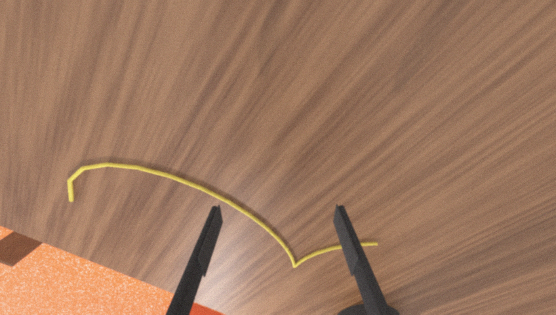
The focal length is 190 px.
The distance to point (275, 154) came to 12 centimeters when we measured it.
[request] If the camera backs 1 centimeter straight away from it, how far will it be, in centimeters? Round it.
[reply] 13 centimeters
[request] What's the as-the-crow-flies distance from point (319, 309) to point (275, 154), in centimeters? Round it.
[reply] Approx. 20 centimeters
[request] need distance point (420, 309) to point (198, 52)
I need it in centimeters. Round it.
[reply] Approx. 30 centimeters
